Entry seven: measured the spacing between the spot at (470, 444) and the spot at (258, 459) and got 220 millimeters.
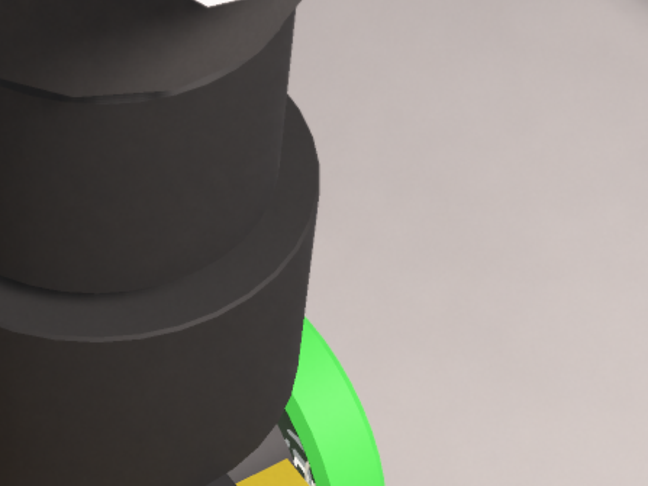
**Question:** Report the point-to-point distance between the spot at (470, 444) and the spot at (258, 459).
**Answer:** Straight line: 220 millimeters.

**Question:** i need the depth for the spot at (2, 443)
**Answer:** Depth: 424 millimeters.

